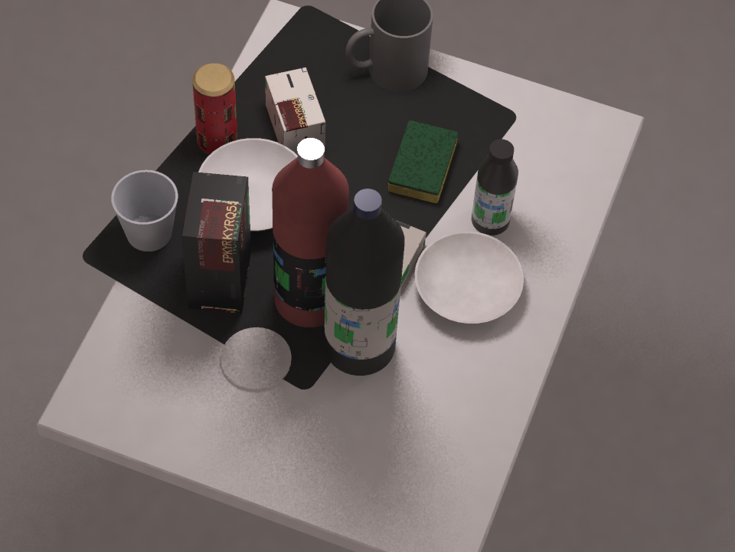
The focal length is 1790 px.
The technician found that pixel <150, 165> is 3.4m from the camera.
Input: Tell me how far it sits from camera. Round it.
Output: It's 3.4m away.
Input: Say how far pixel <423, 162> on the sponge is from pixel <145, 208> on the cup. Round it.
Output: Straight line: 0.4m.
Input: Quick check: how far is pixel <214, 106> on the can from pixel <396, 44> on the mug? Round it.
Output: It comes to 0.3m.
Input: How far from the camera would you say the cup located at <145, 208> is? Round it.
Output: 2.4m.
